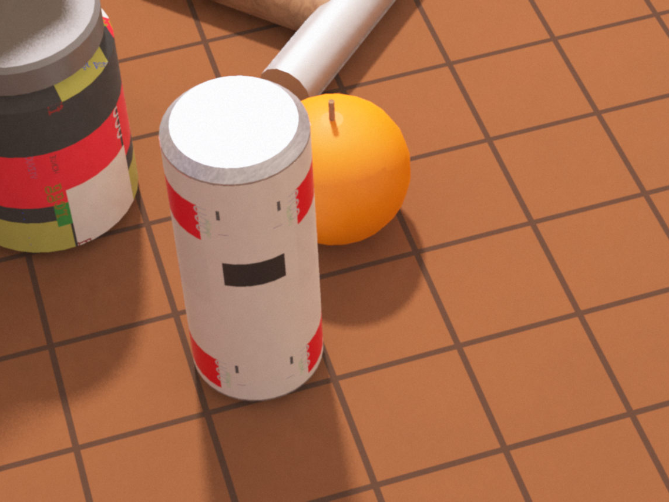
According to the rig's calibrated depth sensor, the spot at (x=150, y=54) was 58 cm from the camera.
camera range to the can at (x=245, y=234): 42 cm.
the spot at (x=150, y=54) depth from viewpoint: 58 cm.
